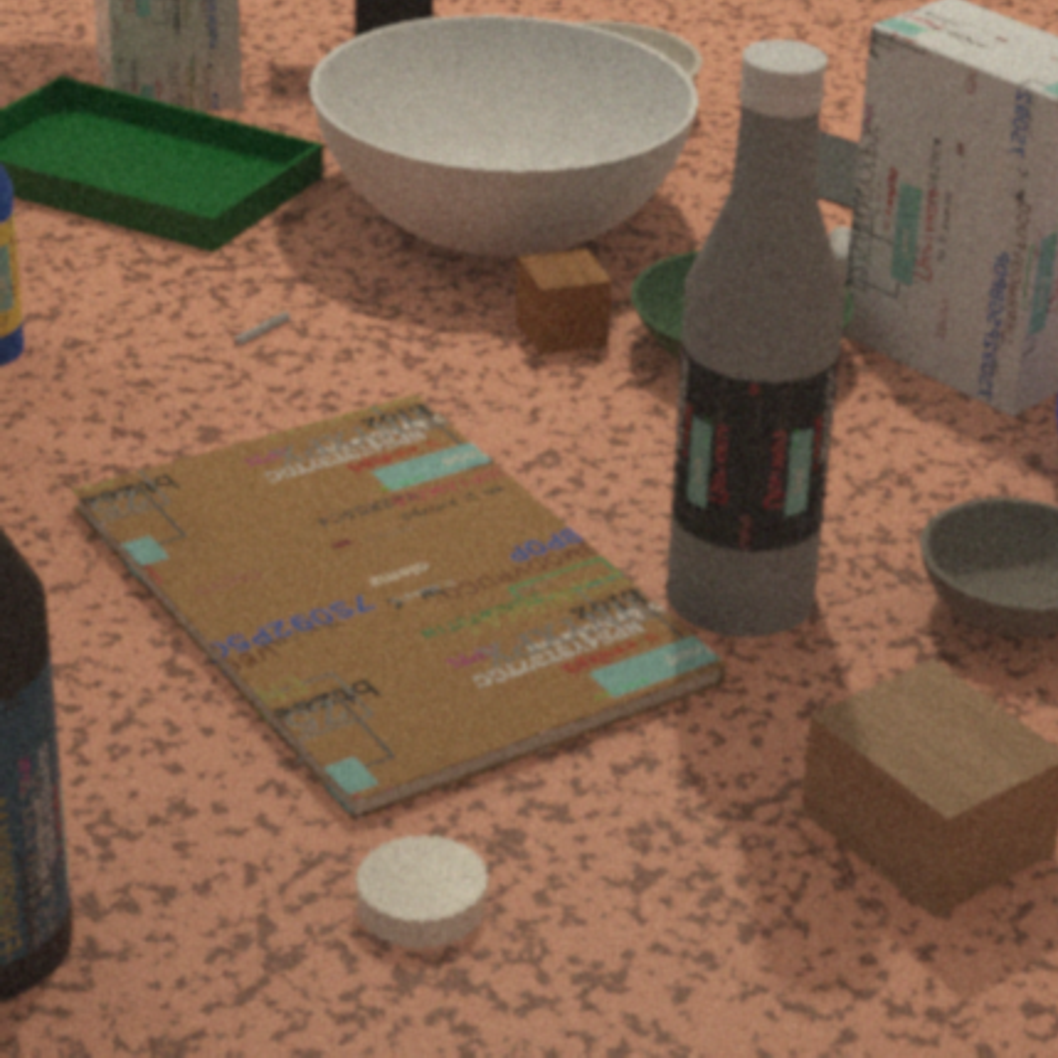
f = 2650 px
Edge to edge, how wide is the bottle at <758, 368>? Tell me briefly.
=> Something like 5.8 centimetres.
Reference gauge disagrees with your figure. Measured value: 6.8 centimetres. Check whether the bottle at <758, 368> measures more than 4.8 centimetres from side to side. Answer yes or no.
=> Yes
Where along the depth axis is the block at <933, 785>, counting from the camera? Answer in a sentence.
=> The depth is 105.6 centimetres.
